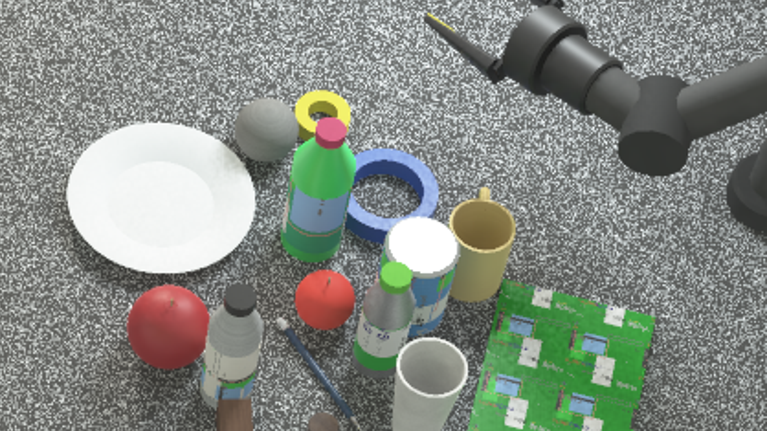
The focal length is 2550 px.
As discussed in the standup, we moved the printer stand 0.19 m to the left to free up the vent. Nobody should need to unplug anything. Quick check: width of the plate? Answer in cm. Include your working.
Depth ≈ 261.6 cm
Edges: (68, 198), (254, 198)
Size in the image = 254 − 68 = 186 px
Physical size = depth × size in the image / focal length = 261.6 × 186 / 2550 = 19.1 cm
